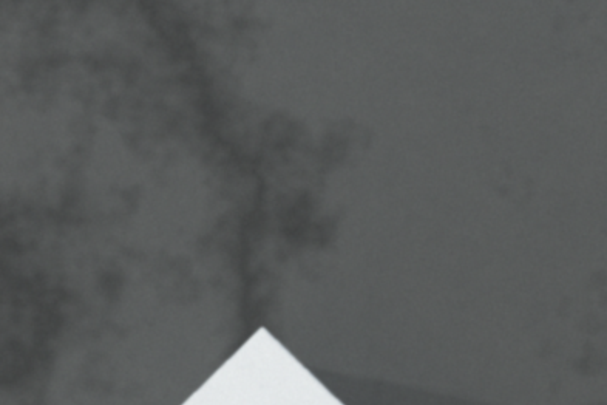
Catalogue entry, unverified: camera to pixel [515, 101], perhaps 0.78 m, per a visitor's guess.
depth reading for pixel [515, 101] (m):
1.04
